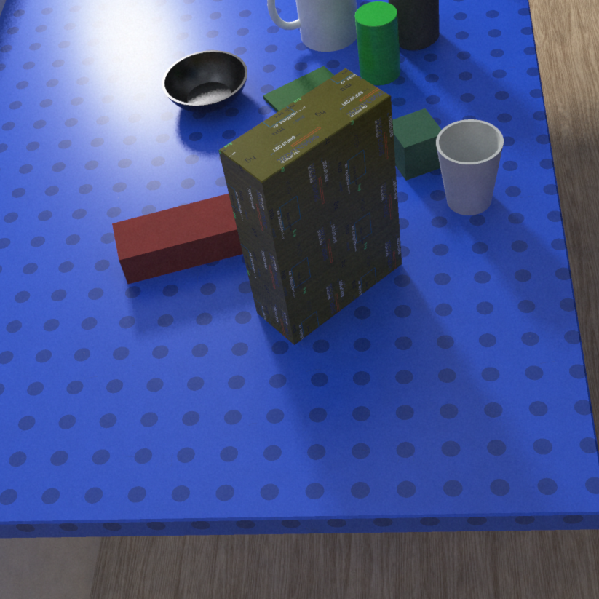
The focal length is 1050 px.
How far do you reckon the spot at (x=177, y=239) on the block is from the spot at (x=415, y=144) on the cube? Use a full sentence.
As the crow flies, the spot at (x=177, y=239) on the block to the spot at (x=415, y=144) on the cube is 274 millimetres.

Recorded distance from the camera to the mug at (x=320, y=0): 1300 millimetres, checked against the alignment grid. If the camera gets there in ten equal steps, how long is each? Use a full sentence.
That would be 130 millimetres.

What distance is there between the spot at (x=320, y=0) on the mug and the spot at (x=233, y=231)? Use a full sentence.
Taking depth into account, the spot at (x=320, y=0) on the mug and the spot at (x=233, y=231) are 363 millimetres apart.

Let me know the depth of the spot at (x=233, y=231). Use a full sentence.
The scene depth at the spot at (x=233, y=231) is 1116 millimetres.

